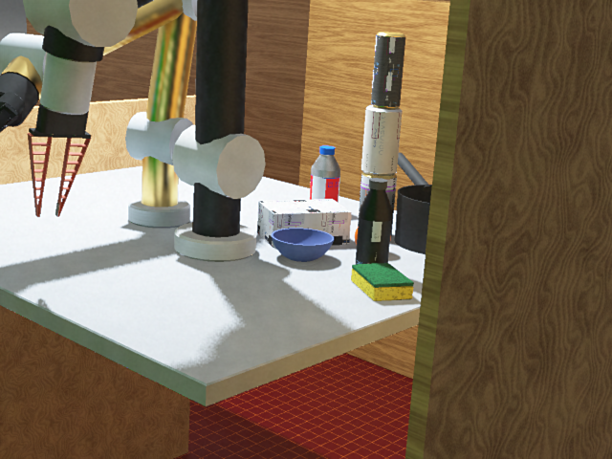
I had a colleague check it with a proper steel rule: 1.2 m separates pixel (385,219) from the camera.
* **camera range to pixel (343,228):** 1.342 m
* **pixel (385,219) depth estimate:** 1.2 m
